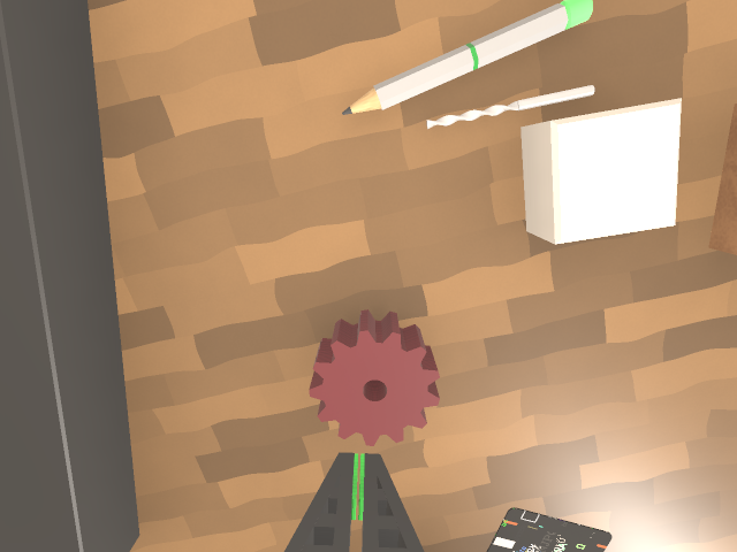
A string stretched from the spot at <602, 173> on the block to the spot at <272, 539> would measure 21.3 centimeters.
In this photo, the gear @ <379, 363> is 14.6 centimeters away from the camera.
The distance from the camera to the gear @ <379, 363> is 14.6 centimeters.
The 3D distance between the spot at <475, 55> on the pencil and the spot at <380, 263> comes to 7.8 centimeters.
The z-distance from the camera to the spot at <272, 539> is 19.6 centimeters.
